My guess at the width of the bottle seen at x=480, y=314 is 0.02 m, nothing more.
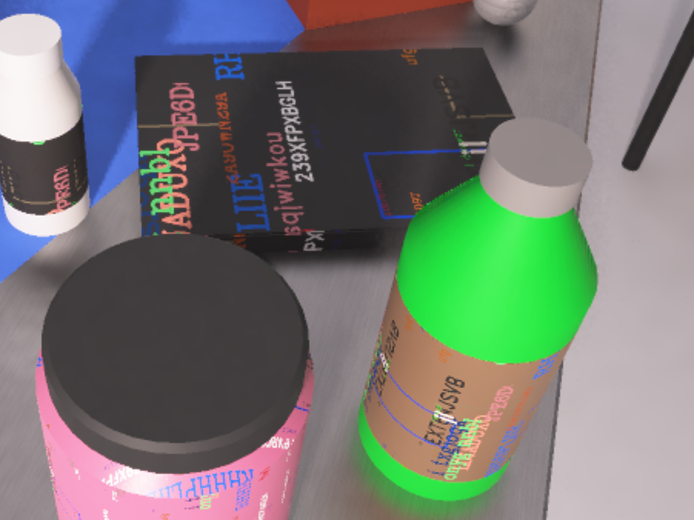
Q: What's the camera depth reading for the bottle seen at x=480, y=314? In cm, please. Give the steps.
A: Real size ≈ 6.0 cm
Opposite edges: (398, 264), (567, 349)
Size in pixels = √((567 - 398)² + (349 - 264)²) = 189 px
Focal length ≈ 940 px
Depth = focal length · real size / size in pixels = 940 · 6.0 / 189 = 29.8 cm
